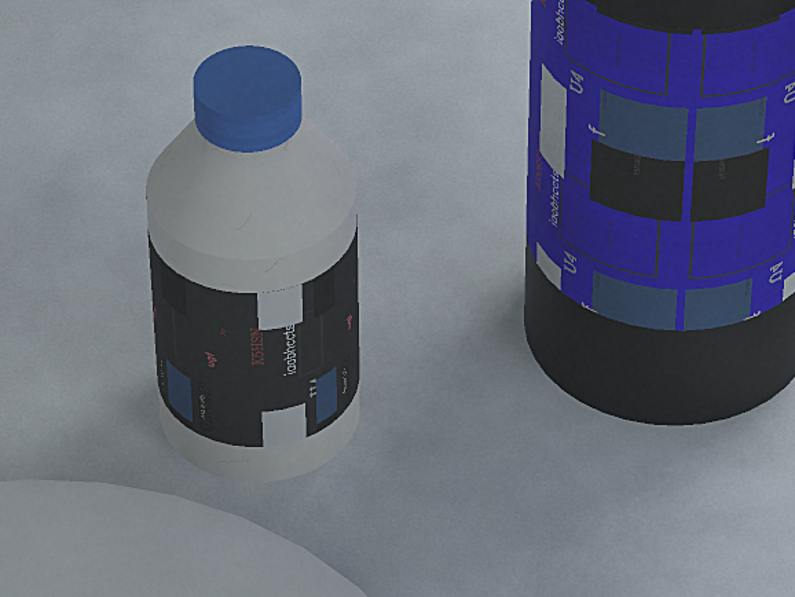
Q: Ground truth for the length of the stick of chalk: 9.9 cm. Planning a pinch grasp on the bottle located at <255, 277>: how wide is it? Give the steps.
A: Depth ≈ 118.5 cm
Edge pixels: (150, 267), (356, 259)
Apparent size = √((356 − 150)² + (267 − 259)²) = 206 px
Focal length ≈ 4170 px
Real size = depth × apparent size / focal length = 118.5 × 206 / 4170 = 5.9 cm
